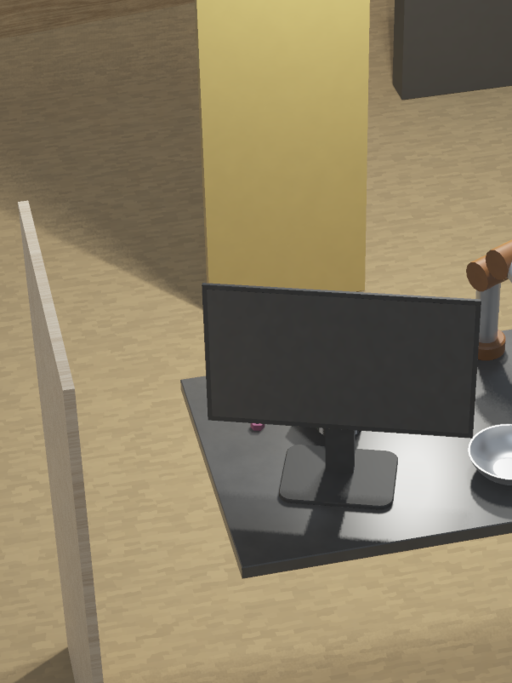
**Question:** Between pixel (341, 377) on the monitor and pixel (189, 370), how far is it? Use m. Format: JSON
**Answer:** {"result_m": 1.69}

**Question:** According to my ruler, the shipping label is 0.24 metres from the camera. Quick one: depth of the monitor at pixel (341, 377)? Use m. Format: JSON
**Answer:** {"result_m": 3.5}

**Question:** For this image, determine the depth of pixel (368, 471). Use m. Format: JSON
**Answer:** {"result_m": 3.64}

